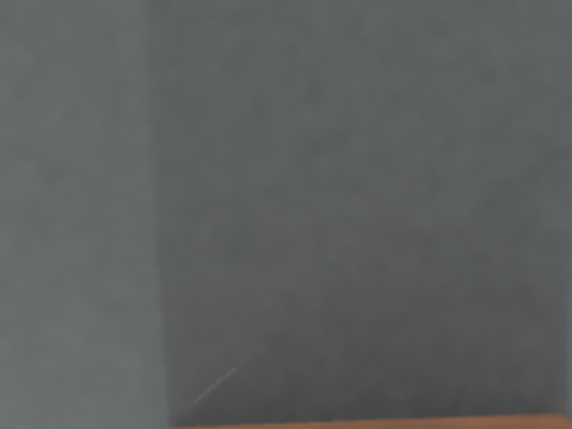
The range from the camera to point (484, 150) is 18.6 centimetres.
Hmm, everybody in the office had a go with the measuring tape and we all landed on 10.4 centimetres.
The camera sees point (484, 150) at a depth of 10.4 centimetres.
